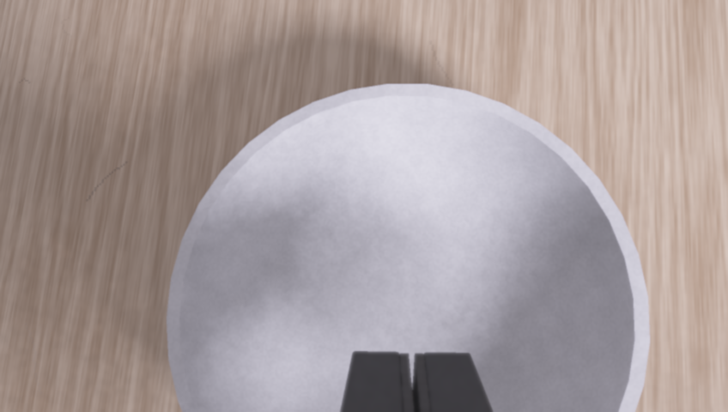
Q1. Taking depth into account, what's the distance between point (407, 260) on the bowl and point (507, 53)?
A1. roughly 6.5 cm

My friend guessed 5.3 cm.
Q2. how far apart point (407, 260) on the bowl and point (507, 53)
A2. Close to 6.5 cm.

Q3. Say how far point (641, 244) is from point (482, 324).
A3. Approximately 4.6 cm.

